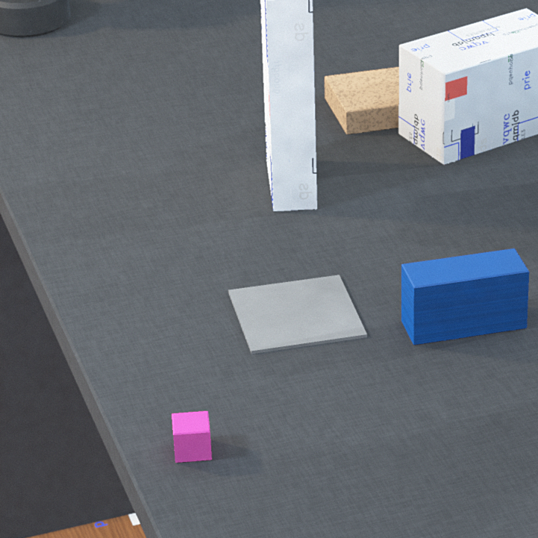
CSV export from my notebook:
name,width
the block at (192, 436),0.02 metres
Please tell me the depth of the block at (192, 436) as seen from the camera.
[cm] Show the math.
Real size: about 2.0 cm, as given
Opposite edges: (174, 438), (209, 435)
Size in pixels = sqrt((209 - 174)^2 + (438 - 435)^2) = 35 px
Focal length: about 2070 px
Distance = focal length * real size / size in pixels = 2070 * 2.0 / 35 = 118.3 cm
